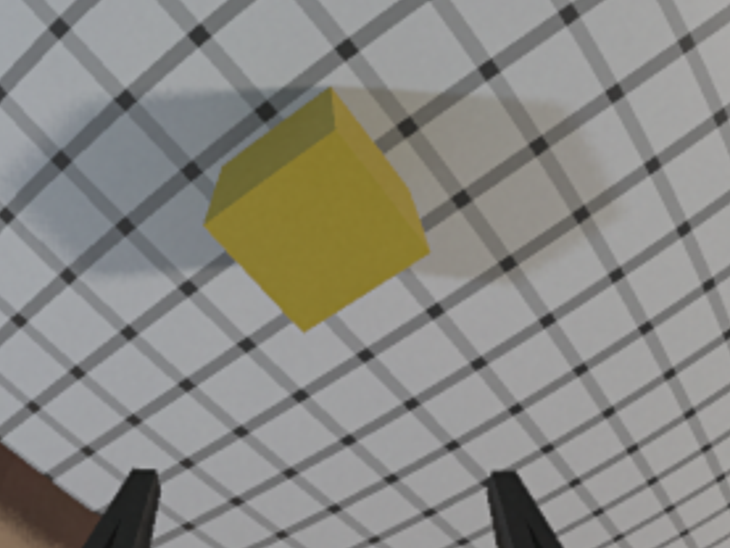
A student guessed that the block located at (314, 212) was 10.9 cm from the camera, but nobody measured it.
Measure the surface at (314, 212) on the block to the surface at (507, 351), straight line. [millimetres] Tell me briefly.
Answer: approx 120 millimeters
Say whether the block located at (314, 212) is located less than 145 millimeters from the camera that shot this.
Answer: no
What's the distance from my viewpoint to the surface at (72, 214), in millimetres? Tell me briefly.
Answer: The depth is 222 millimeters.
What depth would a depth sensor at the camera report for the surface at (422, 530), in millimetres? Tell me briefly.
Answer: Roughly 319 millimeters from the viewpoint.
